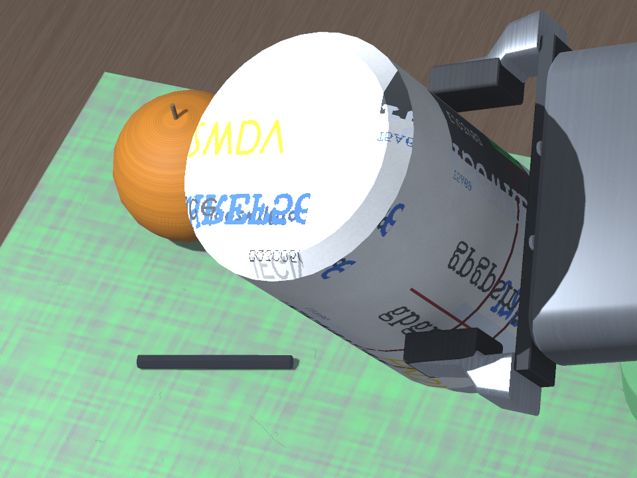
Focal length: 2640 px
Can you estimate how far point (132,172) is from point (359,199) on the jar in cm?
Around 54.7 cm.

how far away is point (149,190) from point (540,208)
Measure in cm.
Around 52.5 cm.

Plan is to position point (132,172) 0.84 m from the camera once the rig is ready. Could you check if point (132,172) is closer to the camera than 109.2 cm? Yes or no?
No.

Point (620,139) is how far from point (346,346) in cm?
Around 50.8 cm.

